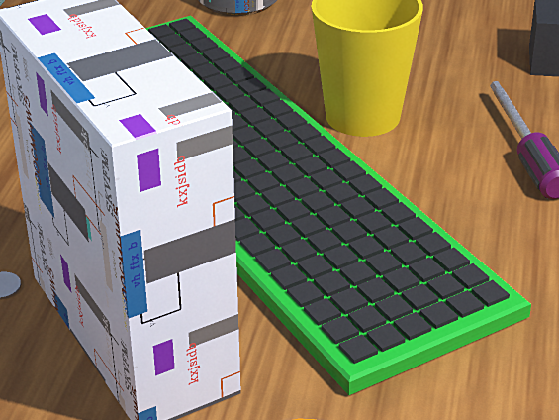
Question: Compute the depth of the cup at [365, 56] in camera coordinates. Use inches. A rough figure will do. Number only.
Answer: 35

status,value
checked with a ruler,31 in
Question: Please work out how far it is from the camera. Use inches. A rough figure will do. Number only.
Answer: 31

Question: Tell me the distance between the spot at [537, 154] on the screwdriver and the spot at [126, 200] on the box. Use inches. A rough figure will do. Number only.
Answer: 13

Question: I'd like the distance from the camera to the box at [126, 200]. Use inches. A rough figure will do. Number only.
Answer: 21

